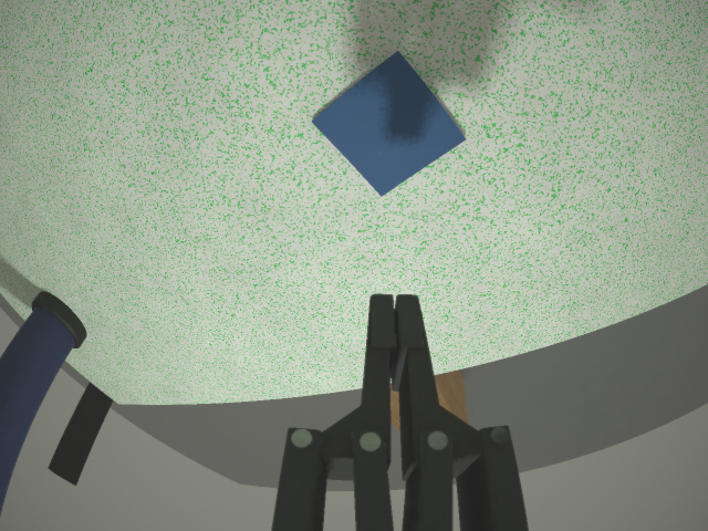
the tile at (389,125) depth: 154 millimeters
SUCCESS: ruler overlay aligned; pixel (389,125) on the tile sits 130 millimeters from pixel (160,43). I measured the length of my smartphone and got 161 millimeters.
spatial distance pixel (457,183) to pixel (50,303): 431 millimeters
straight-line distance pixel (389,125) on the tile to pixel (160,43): 130 millimeters
